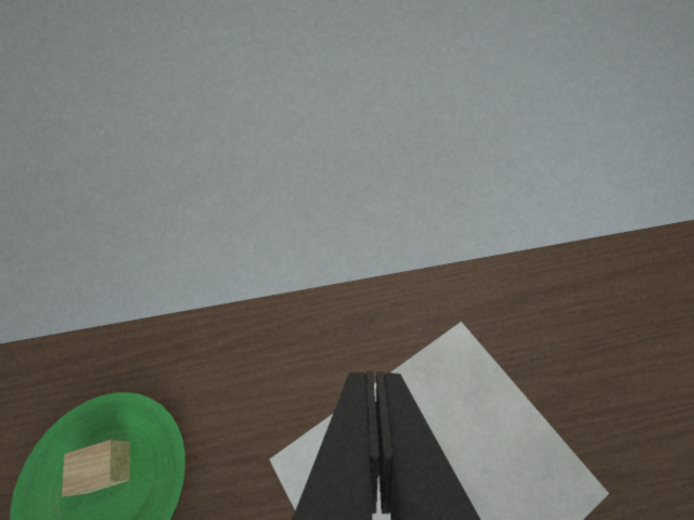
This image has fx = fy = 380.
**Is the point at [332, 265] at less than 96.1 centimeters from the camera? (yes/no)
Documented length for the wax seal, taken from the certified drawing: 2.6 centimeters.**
no

